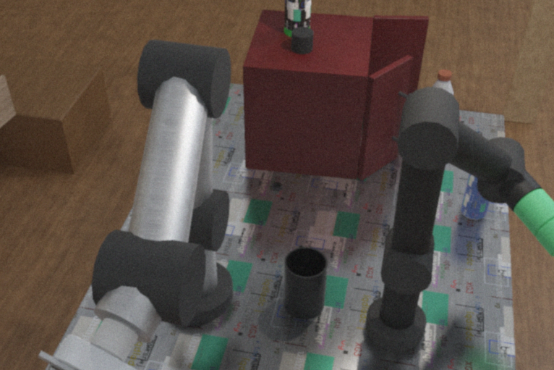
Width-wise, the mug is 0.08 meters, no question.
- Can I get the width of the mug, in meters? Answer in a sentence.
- It's 0.08 meters.
